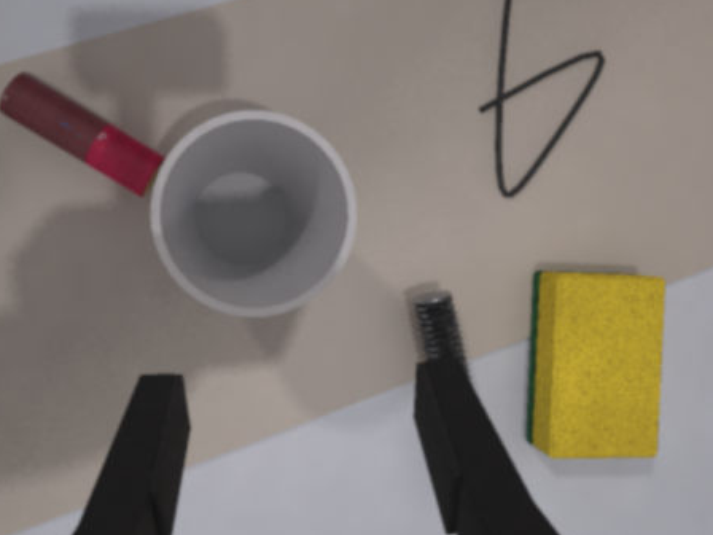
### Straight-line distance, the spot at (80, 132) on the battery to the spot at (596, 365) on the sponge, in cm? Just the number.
25.9

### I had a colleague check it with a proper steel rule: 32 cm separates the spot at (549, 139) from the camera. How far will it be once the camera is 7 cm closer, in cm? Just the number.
25

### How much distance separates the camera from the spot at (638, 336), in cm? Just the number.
31

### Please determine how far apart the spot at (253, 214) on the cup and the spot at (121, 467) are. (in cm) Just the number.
20.7

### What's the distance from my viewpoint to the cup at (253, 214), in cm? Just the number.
28.2

